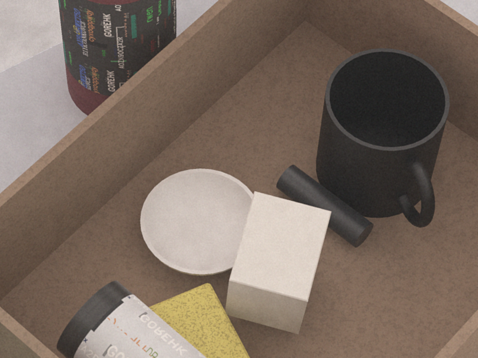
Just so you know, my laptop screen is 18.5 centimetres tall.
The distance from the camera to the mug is 123.2 centimetres.
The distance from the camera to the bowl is 119.3 centimetres.
